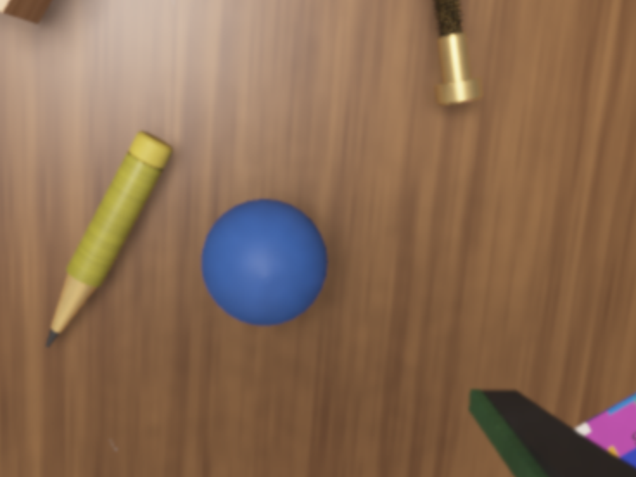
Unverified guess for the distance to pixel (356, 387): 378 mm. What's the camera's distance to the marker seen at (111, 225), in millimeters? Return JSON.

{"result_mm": 217}

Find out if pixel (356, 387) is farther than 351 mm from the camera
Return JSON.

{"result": false}

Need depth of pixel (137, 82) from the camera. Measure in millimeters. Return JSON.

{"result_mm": 221}

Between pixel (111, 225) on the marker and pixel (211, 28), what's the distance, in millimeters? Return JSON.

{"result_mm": 77}

